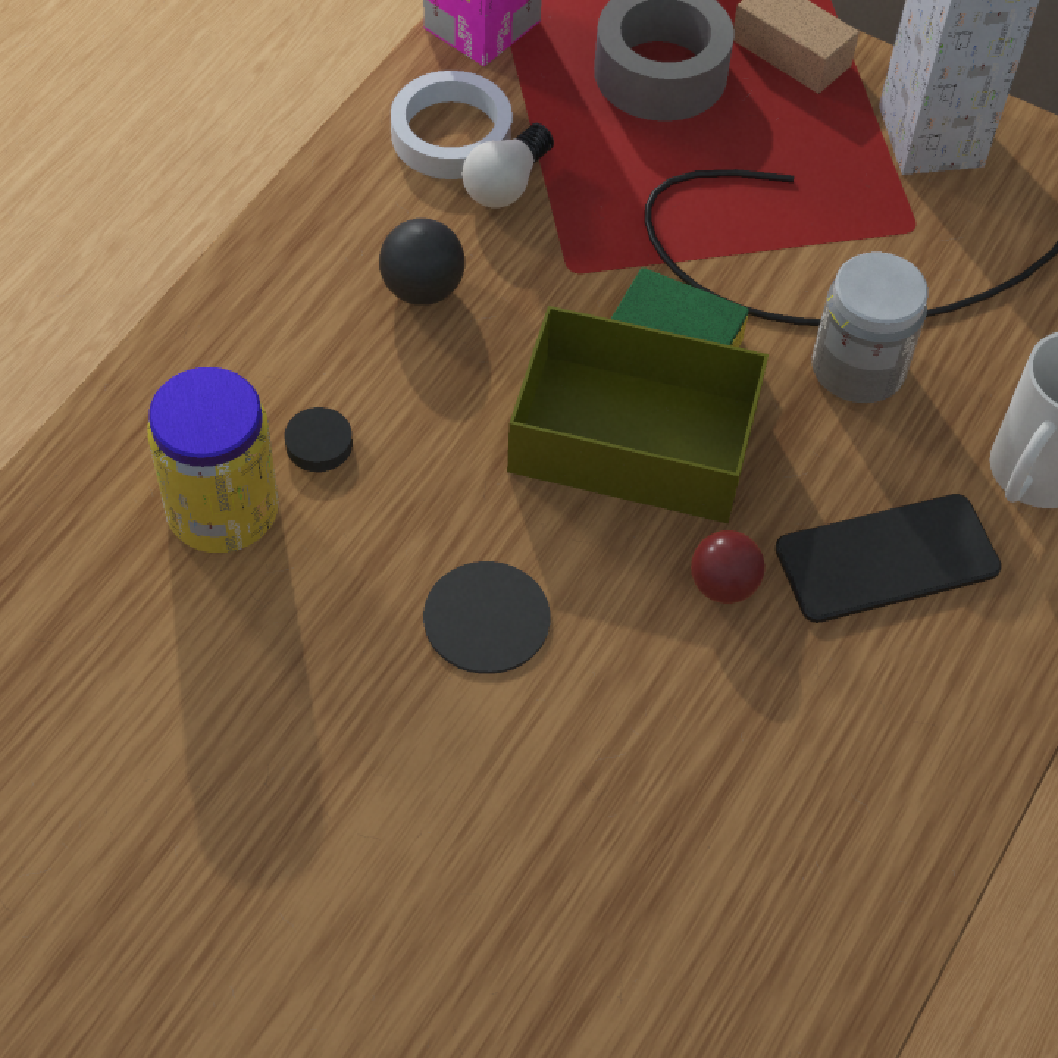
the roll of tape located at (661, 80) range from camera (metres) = 1.59
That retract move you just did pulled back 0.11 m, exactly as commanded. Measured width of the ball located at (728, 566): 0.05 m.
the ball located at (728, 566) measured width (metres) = 0.05
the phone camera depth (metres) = 1.4
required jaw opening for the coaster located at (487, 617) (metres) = 0.09
